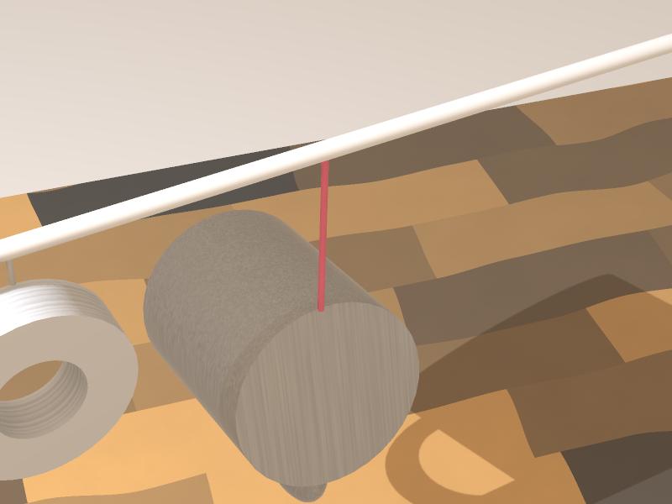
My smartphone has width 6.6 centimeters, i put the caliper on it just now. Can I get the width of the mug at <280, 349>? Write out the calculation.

Depth ≈ 56.0 cm
Opposite edges: (204, 407), (354, 281)
Size in the image = √((354 − 204)² + (407 − 281)²) = 196 px
Focal length ≈ 1460 px
True size = depth × size in the image ÷ focal length = 56.0 × 196 ÷ 1460 = 7.5 cm
